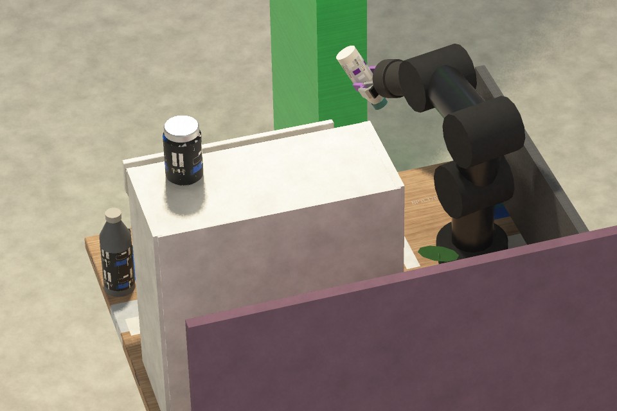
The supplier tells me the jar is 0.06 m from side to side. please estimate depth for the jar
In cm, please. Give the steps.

Real size = 6.0 cm (your figure)
Endpoints: (164, 151), (202, 149)
Apparent size = √((202 - 164)² + (151 - 149)²) = 38 px
Focal length ≈ 2430 px
Distance from the camera = focal length × real size / apparent size = 2430 × 6.0 / 38 = 383.7 cm
